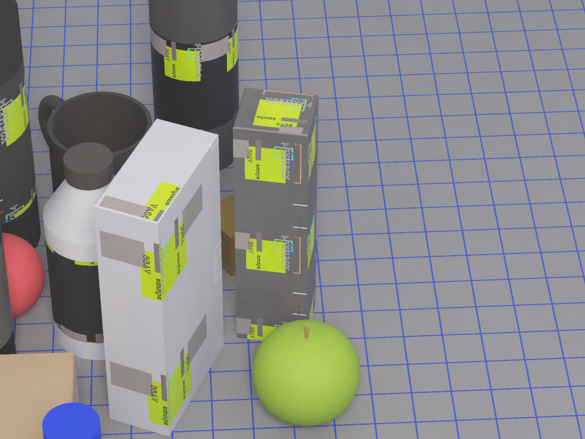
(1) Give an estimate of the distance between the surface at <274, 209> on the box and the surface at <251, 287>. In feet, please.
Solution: 0.2 feet.
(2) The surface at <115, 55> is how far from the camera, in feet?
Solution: 5.2 feet.
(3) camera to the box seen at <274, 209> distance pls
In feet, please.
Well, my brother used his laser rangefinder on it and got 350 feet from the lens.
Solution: I think there's been a mix-up: it looks like 4.2 feet, not 350 feet.
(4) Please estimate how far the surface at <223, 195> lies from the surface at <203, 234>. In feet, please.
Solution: 0.7 feet.
